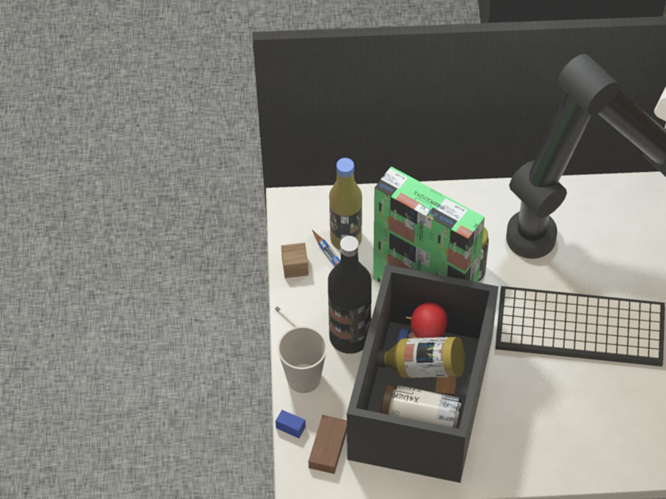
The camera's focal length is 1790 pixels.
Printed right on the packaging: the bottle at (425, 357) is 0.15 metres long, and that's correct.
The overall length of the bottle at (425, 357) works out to 0.15 metres.
